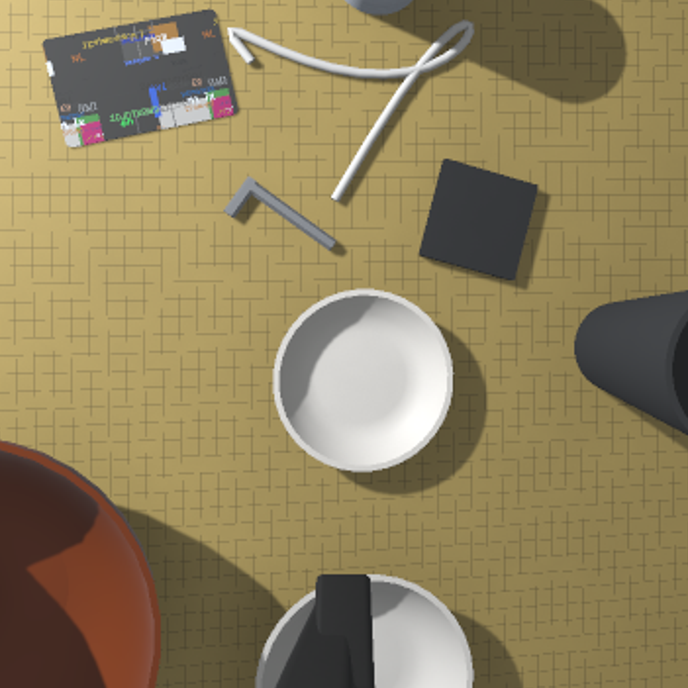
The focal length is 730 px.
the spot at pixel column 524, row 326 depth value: 15 inches.
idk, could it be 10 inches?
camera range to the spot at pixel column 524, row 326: 15 inches.
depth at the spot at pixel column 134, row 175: 14 inches.
